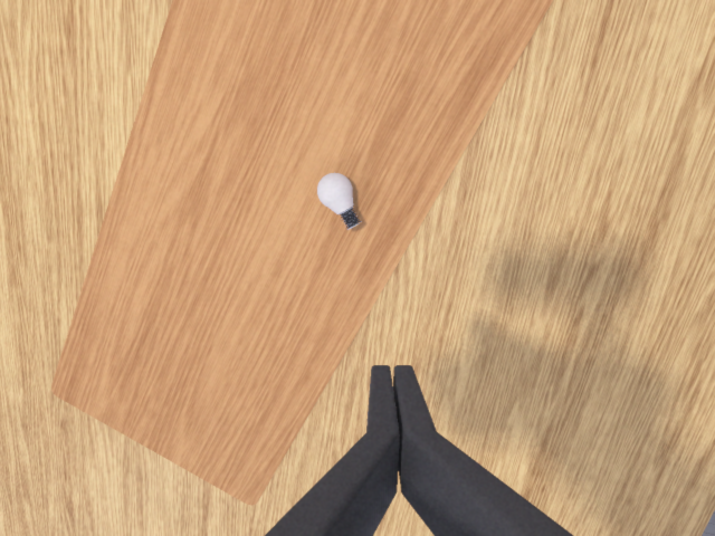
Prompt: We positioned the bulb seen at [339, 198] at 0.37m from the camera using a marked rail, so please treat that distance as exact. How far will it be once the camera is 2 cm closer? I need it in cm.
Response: 35 cm

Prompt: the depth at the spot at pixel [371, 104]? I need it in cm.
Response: roughly 37.4 cm

